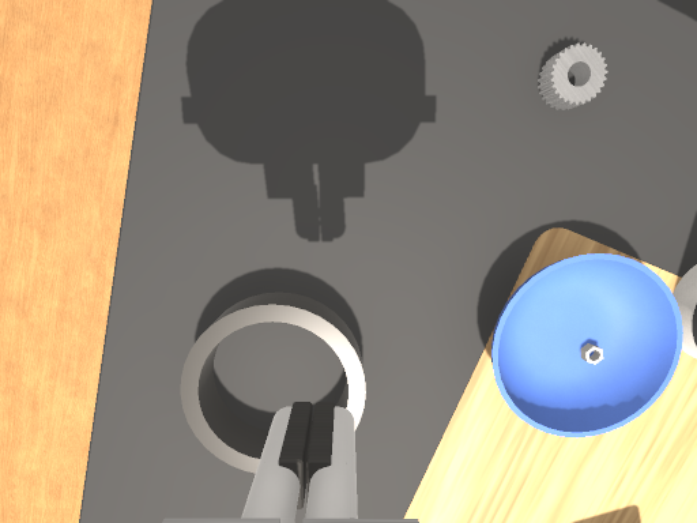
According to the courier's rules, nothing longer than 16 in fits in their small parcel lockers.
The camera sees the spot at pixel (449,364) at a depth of 8.6 in.
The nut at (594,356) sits 8.4 in from the camera.
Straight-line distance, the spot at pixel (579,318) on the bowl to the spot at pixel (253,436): 7.7 in.
